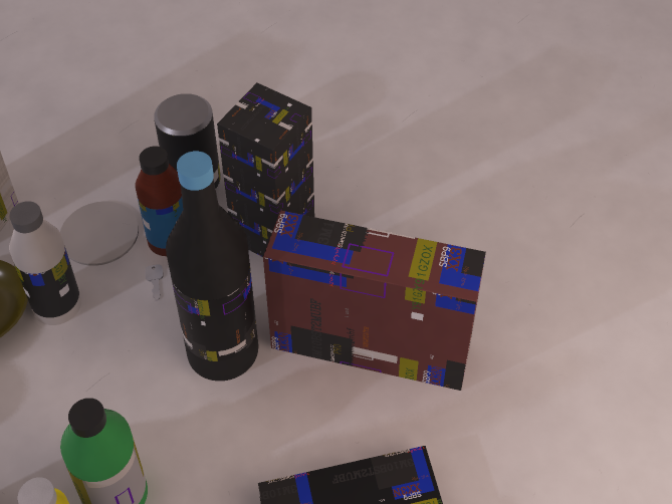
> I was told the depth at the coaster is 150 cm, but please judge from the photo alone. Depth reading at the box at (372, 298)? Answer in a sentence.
It's about 99.2 cm away.
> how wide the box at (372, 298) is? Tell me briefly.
The box at (372, 298): about 20.4 cm.
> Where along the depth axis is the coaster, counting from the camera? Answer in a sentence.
The depth is 120.3 cm.
